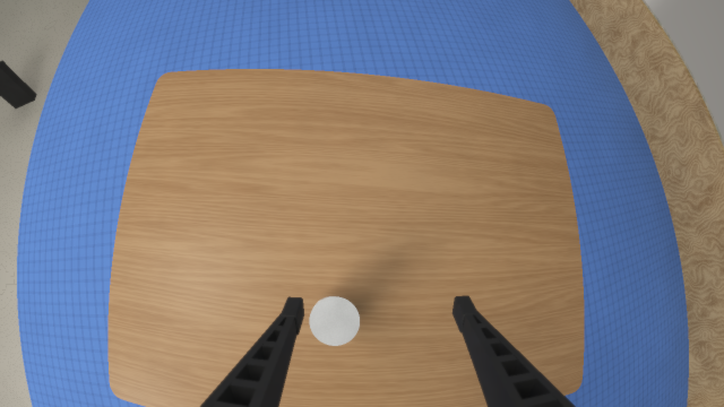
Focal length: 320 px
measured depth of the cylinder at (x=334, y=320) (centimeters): 19.3
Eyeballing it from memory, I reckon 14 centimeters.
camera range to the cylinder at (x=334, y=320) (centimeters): 19.3
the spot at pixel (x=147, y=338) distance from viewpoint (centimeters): 22.7
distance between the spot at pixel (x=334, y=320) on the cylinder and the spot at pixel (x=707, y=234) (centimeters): 55.4
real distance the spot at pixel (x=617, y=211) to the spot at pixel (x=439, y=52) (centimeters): 31.8
